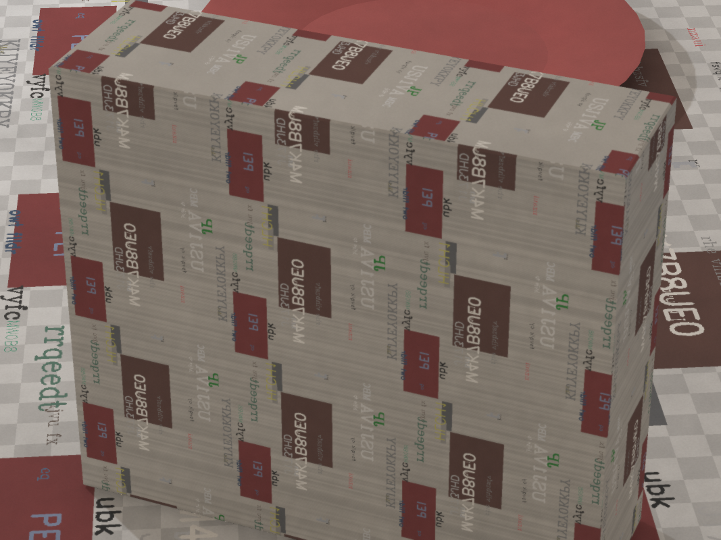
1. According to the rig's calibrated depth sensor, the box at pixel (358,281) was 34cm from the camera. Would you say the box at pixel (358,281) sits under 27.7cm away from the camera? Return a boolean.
false
